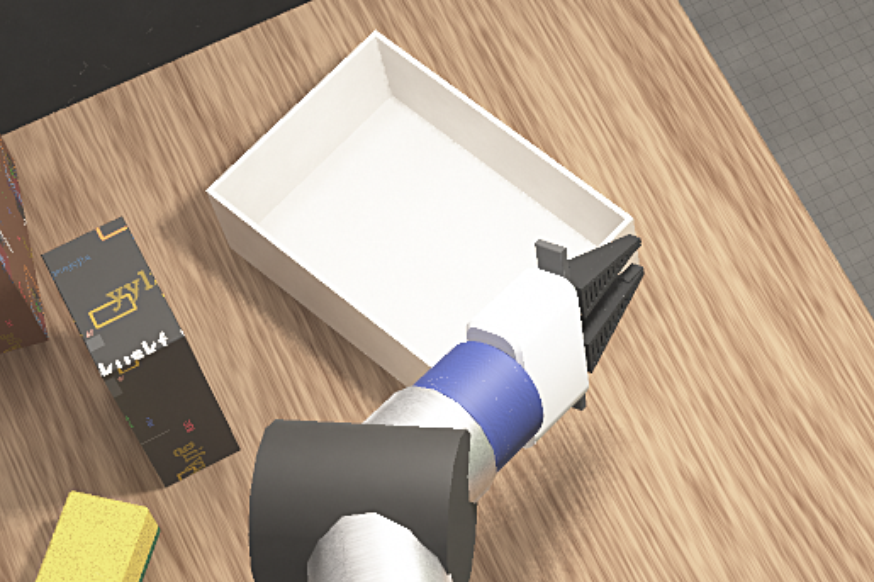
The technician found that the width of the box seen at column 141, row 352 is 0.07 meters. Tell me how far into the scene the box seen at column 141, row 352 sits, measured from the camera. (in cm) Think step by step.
True size = 7.0 cm, as given
Edge pixels: (100, 373), (182, 332)
Apparent size = sqrt((182 - 100)^2 + (373 - 332)^2) = 92 px
Focal length: about 2500 px
Distance = focal length * true size / apparent size = 2500 * 7.0 / 92 = 190.2 cm
